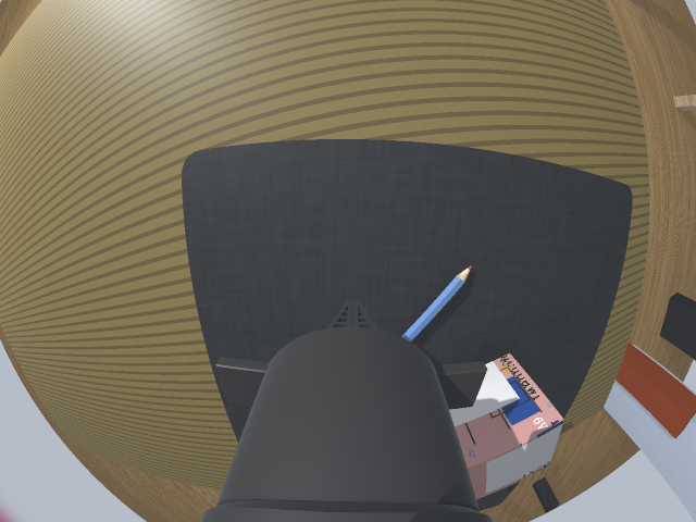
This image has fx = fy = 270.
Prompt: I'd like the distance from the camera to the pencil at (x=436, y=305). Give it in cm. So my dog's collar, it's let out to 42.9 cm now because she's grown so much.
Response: 19.9 cm

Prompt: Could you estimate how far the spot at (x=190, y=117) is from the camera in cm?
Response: 16.7 cm

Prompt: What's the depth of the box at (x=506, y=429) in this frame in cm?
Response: 15.2 cm

